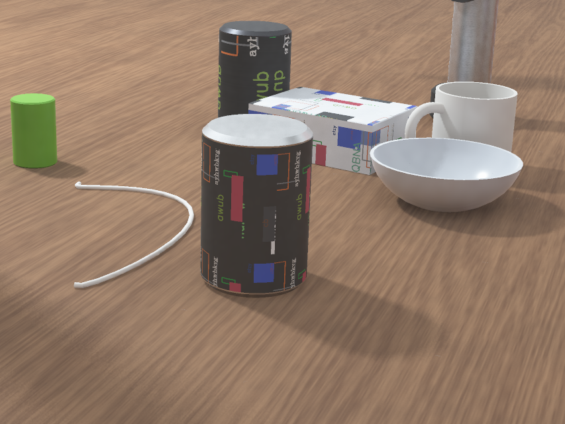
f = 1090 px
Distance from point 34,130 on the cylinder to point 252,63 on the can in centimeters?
23.3 centimetres
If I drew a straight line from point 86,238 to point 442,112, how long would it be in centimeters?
36 centimetres
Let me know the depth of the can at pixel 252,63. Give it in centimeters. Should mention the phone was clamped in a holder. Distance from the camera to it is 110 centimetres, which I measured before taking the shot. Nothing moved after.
110 centimetres
